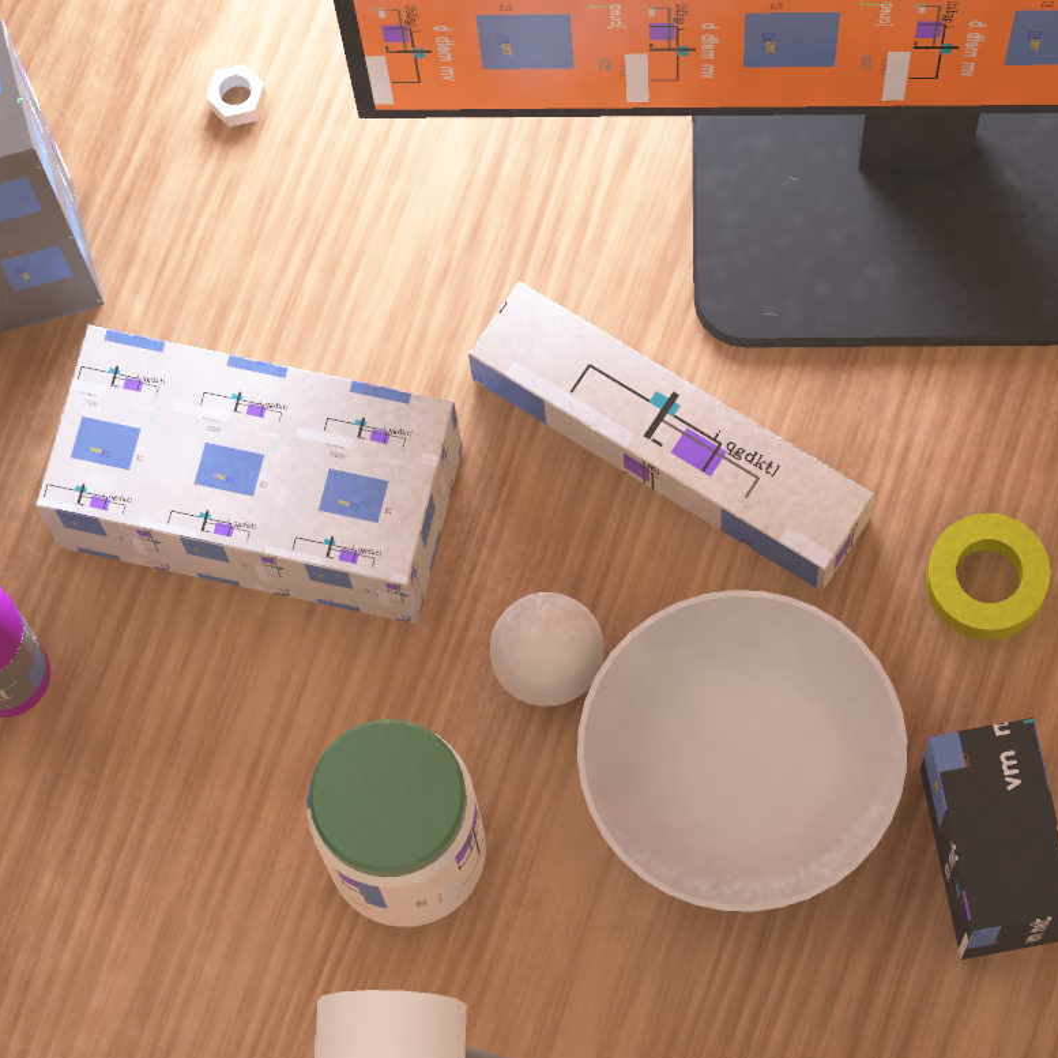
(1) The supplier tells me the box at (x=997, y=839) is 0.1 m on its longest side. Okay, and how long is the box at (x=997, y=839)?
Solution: It's 0.1 m long.
